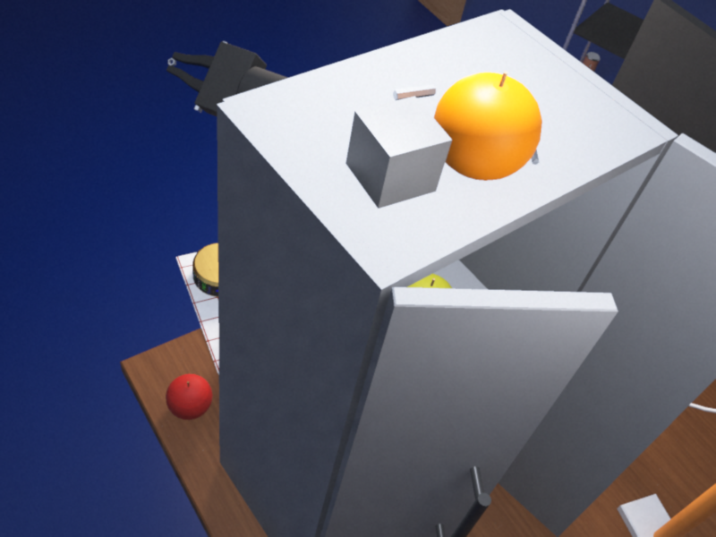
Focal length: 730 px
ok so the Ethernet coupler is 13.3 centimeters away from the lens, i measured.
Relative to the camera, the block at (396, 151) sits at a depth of 43.6 centimeters.
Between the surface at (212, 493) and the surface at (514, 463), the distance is 38.3 centimeters.
